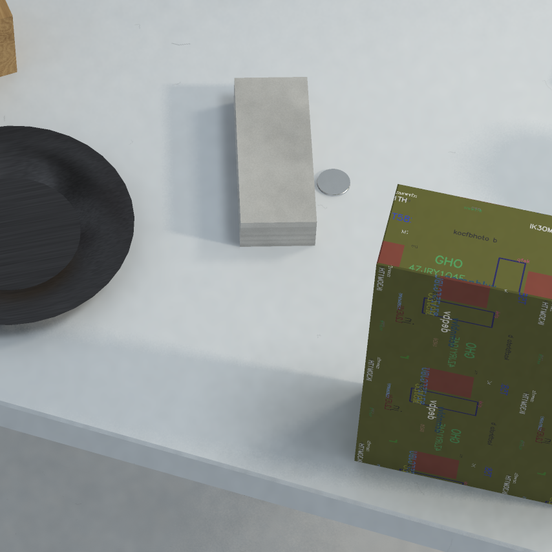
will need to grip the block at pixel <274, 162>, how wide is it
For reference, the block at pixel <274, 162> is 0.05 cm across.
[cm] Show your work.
0.05 cm can't be right, so I'll go by the picture.
Depth ~ 163.2 cm
Edge pixels: (236, 163), (312, 159)
Size in pixels = sqrt((312 - 236)**2 + (163 - 159)**2) = 76 px
Focal length ~ 2430 px
Real size = depth * size in pixels / focal length = 163.2 * 76 / 2430 = 5.1 cm
